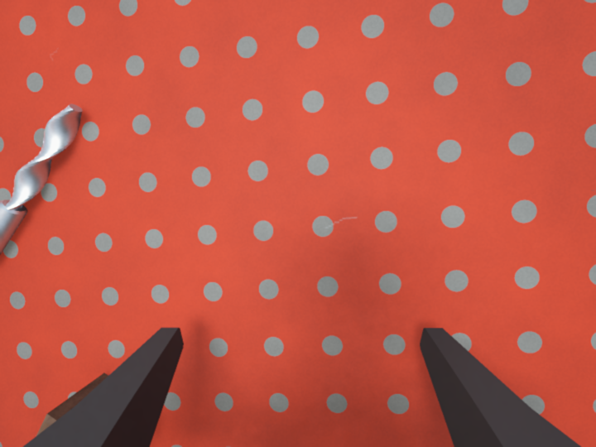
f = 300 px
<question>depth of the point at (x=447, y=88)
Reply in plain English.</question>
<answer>It's 10.9 cm away.</answer>
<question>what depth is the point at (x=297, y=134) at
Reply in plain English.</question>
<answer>About 11.7 cm.</answer>
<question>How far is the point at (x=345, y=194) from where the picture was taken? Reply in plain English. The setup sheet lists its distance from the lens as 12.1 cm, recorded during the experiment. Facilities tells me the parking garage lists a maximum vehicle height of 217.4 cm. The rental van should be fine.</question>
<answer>The depth is 12.1 cm.</answer>
